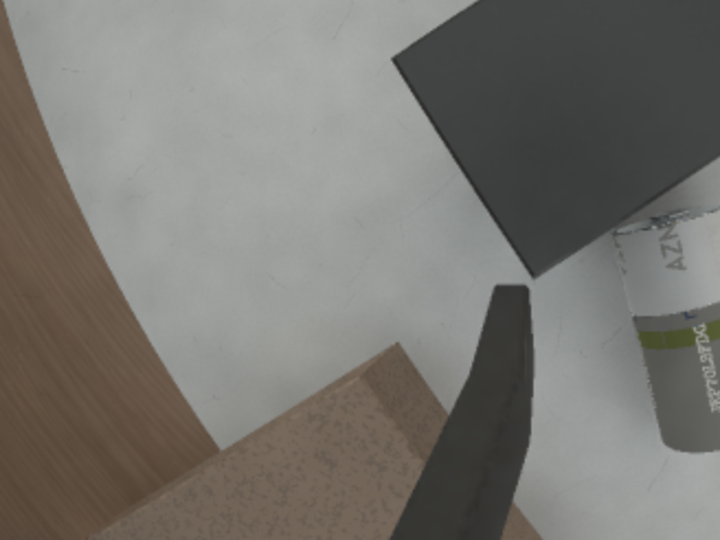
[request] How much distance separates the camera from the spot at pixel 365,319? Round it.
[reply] Close to 20 cm.
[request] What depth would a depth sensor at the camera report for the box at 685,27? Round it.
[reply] Estimated at 8 cm.
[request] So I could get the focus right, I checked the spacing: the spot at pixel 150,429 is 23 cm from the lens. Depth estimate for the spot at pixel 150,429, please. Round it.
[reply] That's 23 cm.
